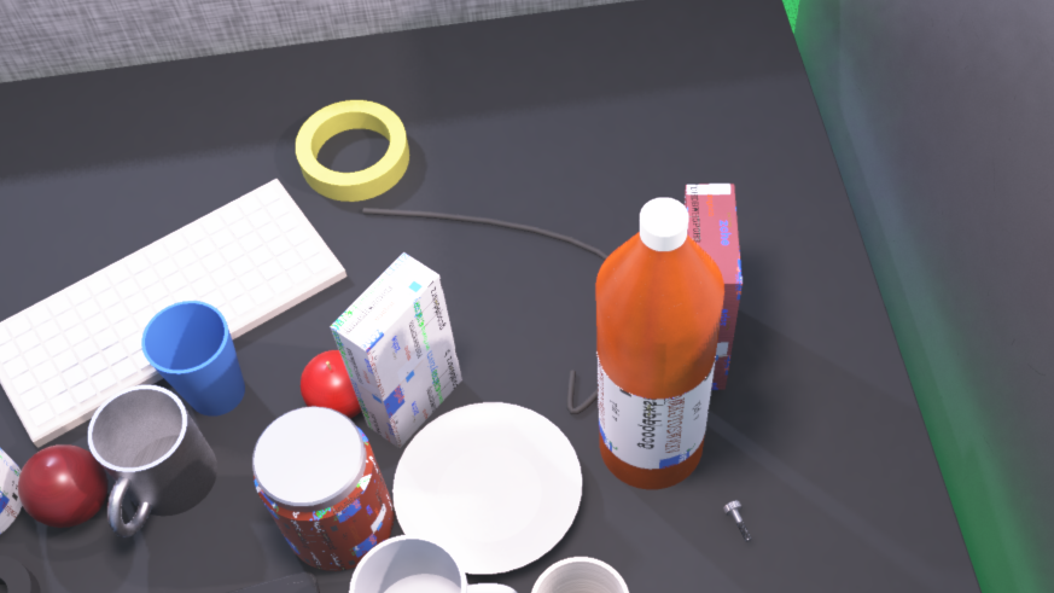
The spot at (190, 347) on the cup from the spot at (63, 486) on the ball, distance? 158 millimetres
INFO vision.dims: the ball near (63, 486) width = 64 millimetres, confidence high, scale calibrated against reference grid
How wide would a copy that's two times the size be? 128 millimetres
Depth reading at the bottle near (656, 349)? 819 millimetres
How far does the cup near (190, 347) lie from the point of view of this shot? 1037 millimetres
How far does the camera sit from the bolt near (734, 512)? 993 millimetres
